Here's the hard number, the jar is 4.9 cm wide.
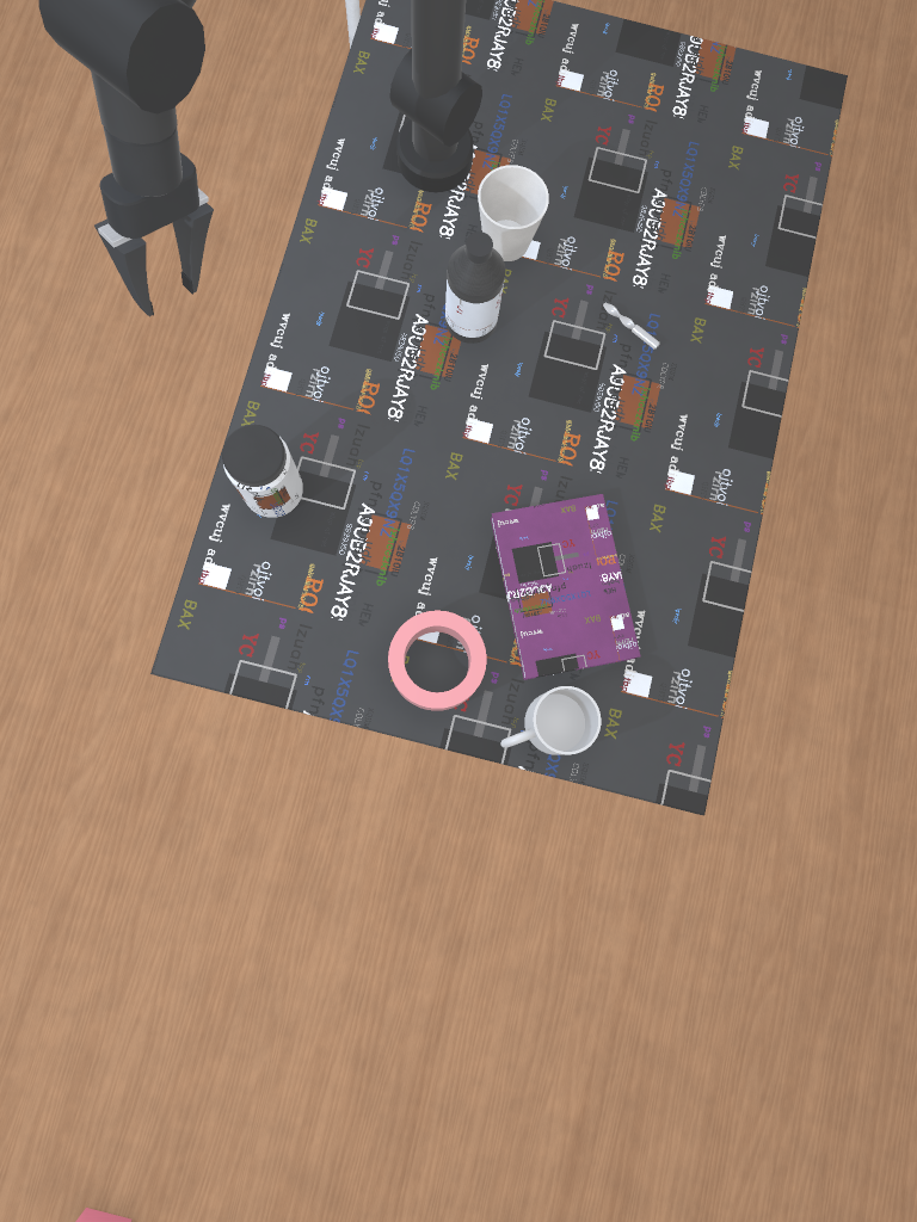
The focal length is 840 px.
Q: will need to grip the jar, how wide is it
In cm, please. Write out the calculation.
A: Actual size ≈ 4.9 cm (given)
Answer: 4.9 cm
